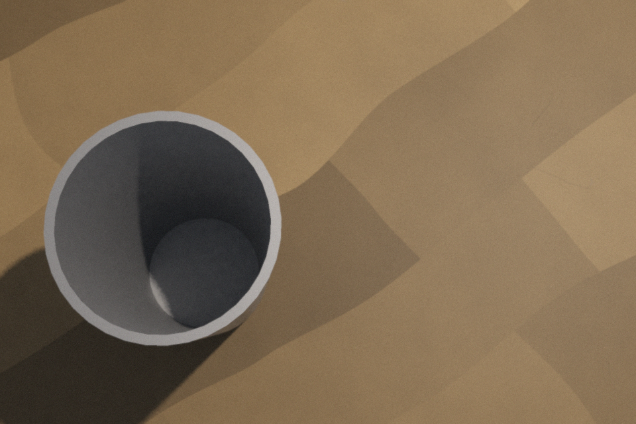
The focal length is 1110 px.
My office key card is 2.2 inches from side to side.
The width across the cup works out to 2.7 inches.
